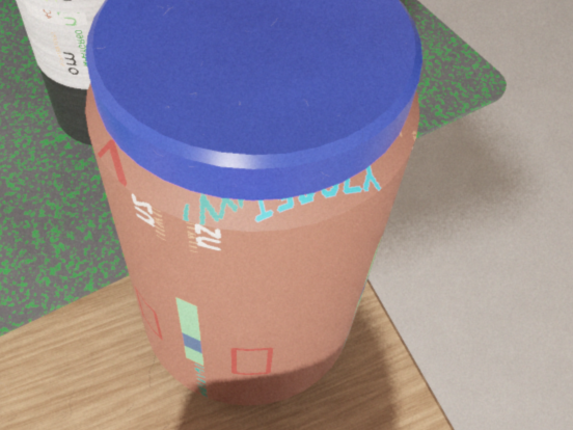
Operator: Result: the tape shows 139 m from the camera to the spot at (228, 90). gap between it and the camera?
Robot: That 139 m doesn't fit this picture. I'd estimate 139mm.
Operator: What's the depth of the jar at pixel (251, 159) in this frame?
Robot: Somewhere near 130mm.
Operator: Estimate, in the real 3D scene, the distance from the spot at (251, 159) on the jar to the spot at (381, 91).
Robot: Around 34mm, point to point.
